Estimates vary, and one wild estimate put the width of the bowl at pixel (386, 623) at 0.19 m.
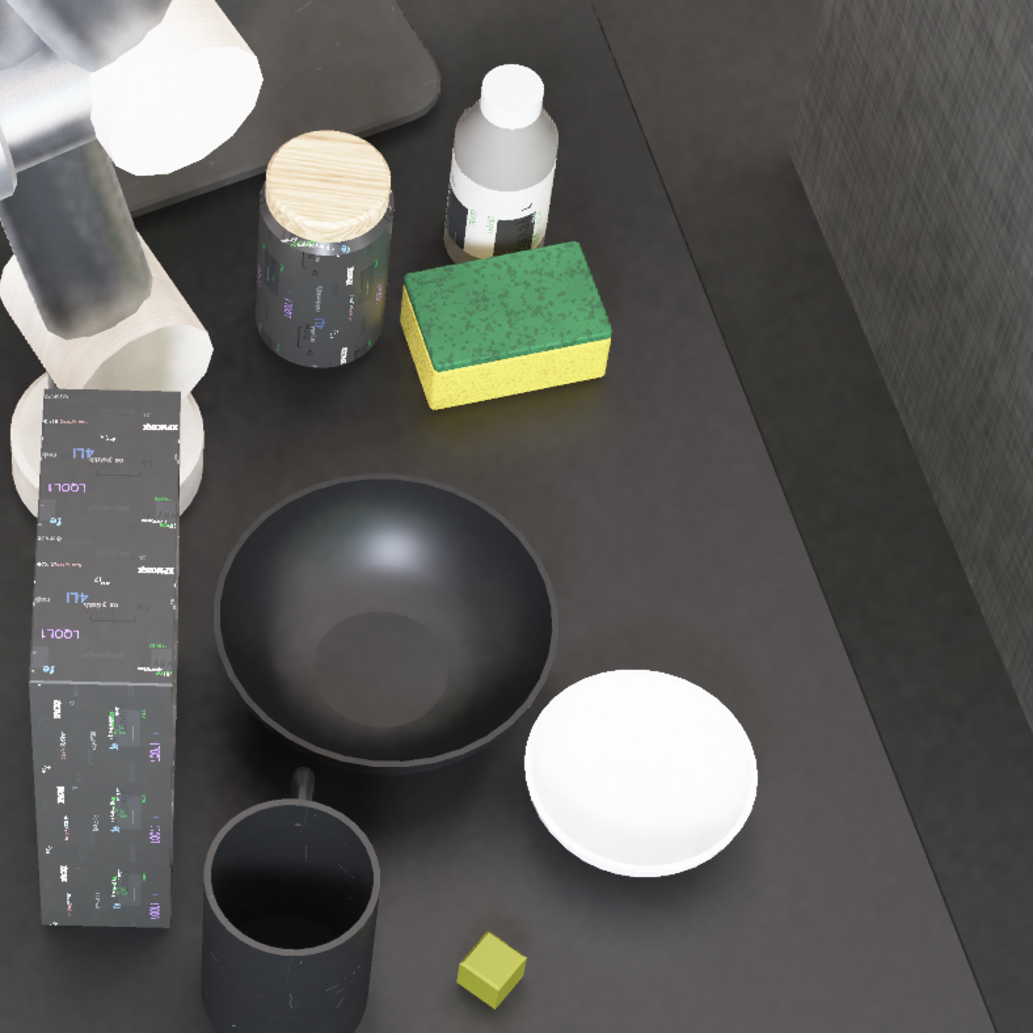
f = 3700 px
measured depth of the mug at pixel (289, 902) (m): 1.68
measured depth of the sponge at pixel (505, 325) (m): 1.82
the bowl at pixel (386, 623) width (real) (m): 0.16
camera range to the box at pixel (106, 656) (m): 1.51
